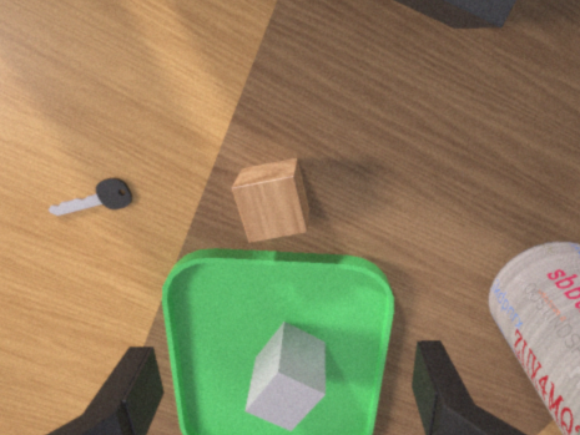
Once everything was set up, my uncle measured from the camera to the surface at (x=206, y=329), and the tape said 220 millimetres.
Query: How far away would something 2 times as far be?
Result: 440 millimetres
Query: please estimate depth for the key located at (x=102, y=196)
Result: 191 millimetres
